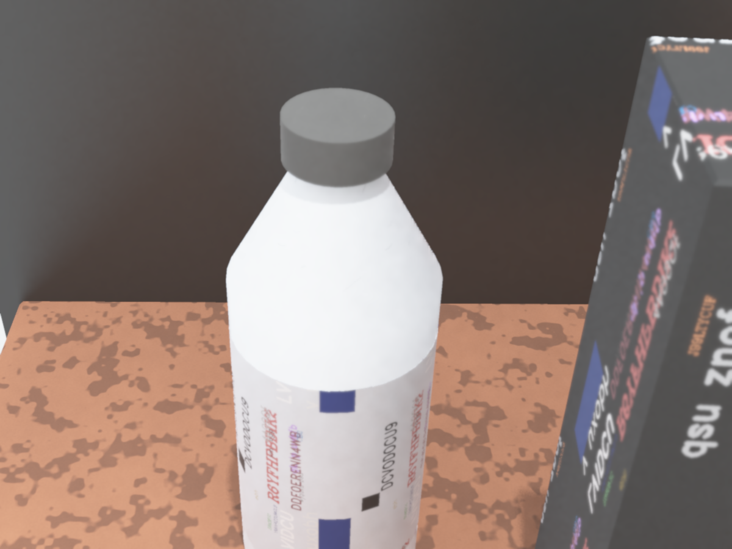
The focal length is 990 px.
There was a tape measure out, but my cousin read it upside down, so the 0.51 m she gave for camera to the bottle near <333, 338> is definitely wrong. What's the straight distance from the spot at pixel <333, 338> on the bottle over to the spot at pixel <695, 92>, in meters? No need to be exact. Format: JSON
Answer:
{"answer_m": 0.11}
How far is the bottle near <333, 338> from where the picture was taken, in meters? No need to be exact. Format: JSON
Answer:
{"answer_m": 0.26}
